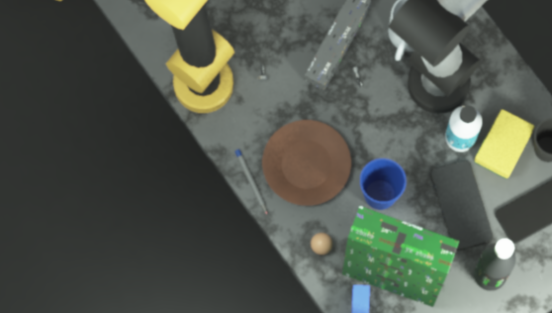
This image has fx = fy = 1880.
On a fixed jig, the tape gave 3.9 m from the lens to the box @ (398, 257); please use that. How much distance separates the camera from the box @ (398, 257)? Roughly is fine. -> 3.9 m
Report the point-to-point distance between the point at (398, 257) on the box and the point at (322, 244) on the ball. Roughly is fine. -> 0.4 m
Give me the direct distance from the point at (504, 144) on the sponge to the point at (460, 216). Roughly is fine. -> 0.2 m
